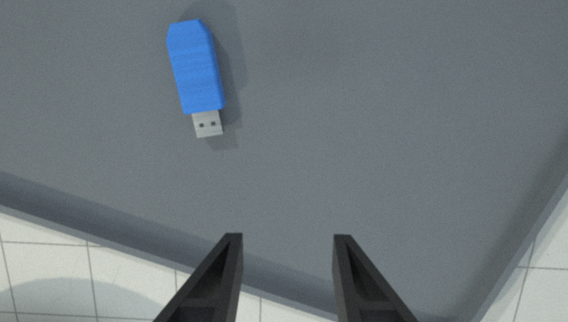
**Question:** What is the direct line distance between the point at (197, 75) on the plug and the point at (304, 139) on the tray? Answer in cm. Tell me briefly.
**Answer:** About 5.5 centimetres, straight-line.

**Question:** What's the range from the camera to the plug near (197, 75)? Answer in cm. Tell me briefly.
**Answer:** Maybe 19.9 centimetres.

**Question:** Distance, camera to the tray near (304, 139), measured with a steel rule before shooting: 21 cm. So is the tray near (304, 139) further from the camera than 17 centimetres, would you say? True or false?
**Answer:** True.

